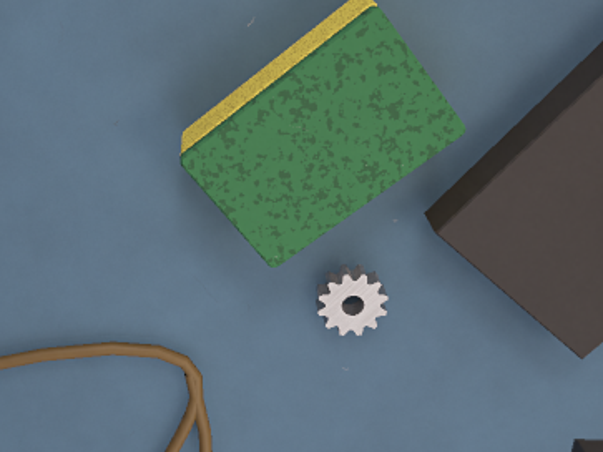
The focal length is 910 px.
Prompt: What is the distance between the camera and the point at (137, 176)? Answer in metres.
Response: 0.386 m

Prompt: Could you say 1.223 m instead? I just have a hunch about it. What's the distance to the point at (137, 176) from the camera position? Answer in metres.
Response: 0.386 m

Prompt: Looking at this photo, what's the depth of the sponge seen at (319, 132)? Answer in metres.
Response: 0.349 m

